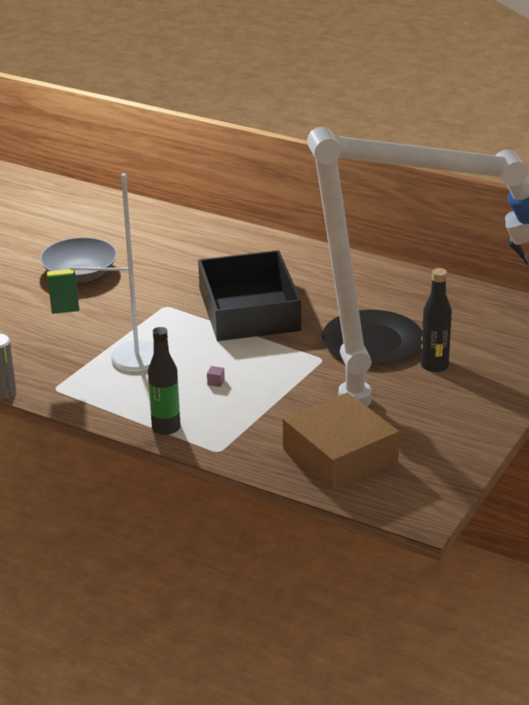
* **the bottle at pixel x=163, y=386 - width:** 0.2 feet
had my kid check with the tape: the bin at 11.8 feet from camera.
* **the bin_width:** 0.7 feet
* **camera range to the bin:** 11.8 feet
